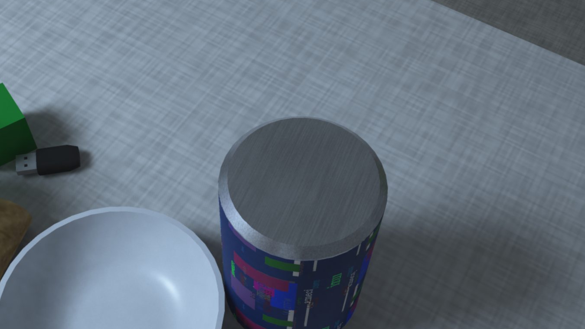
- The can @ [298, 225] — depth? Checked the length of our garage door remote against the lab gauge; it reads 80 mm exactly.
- 309 mm
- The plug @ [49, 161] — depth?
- 441 mm
